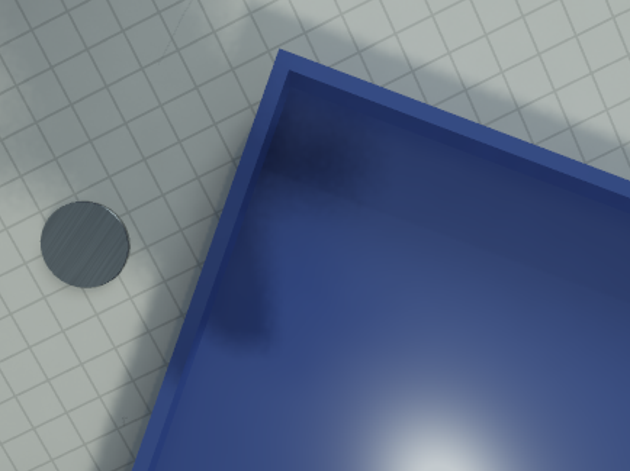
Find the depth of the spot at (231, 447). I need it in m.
About 0.157 m
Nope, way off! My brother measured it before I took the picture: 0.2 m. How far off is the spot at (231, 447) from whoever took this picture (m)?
0.2 m
